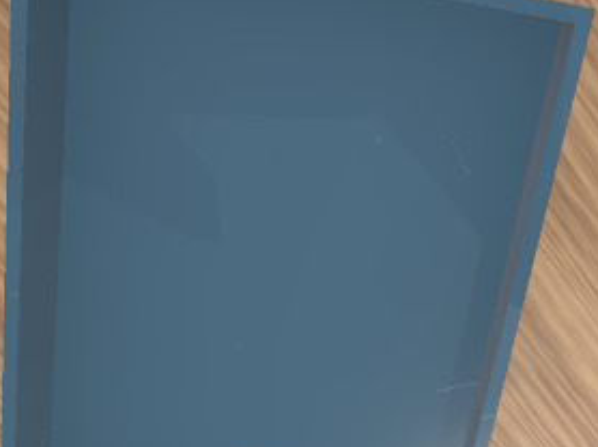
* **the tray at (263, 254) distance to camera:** 20.7 centimetres.
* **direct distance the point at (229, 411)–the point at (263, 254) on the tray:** 4.7 centimetres.
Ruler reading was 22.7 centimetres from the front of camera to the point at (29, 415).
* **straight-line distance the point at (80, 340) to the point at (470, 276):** 11 centimetres.
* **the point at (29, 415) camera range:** 22.7 centimetres.
